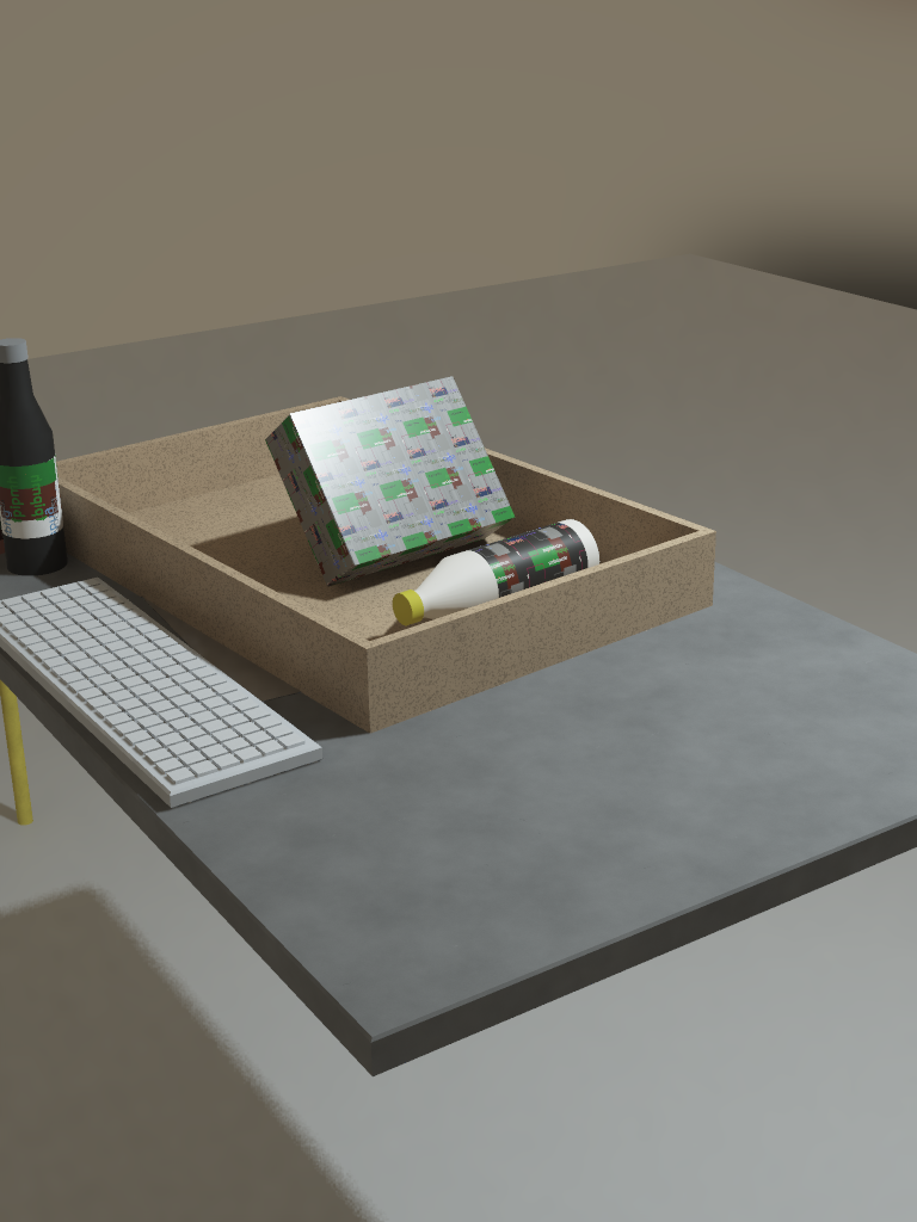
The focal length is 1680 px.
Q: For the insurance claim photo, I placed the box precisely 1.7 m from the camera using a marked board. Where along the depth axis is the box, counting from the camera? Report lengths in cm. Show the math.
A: Depth = 170.0 cm (from the question)
No estimate is needed, so the answer is 170.0 cm.
